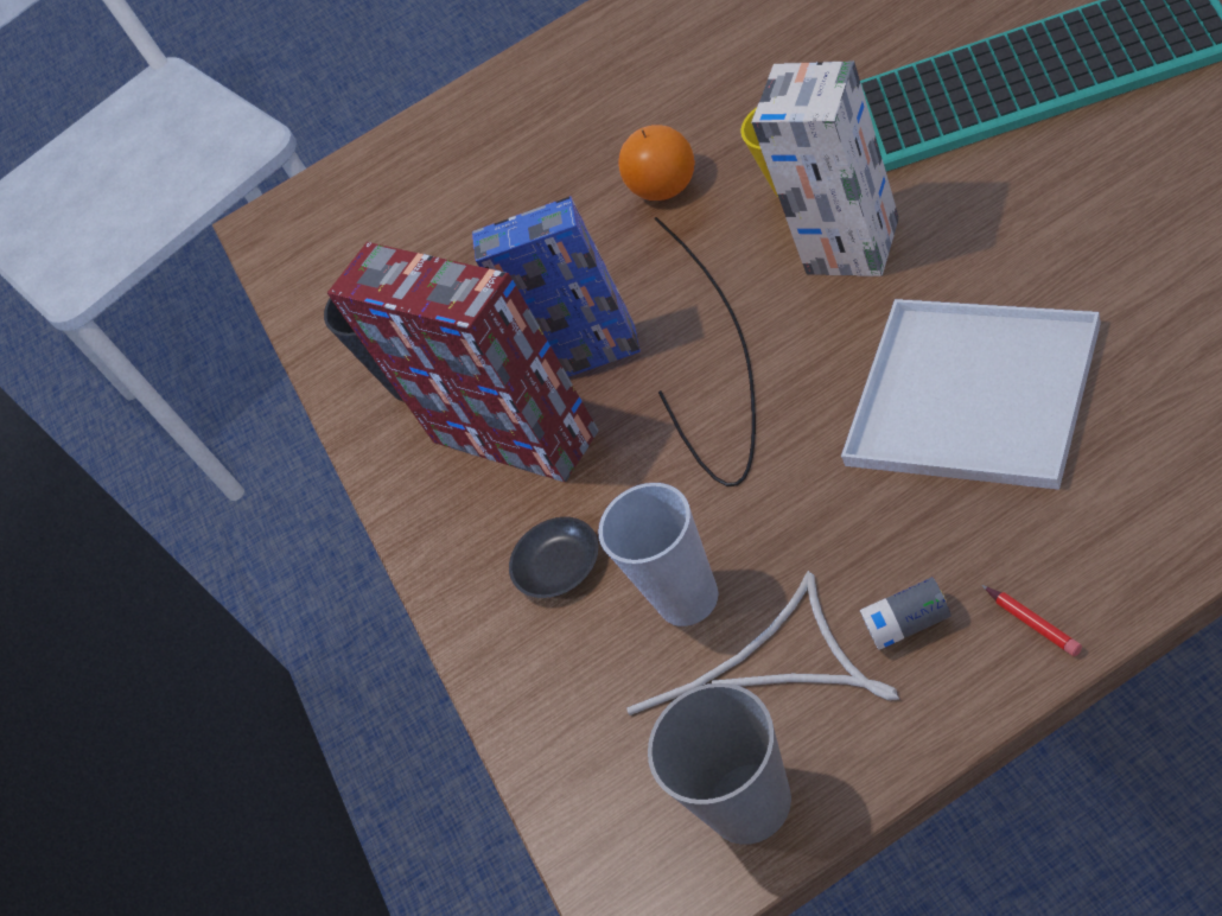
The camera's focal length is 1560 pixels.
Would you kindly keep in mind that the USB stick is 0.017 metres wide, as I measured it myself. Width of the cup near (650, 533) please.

0.06 metres

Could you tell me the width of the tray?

0.18 metres

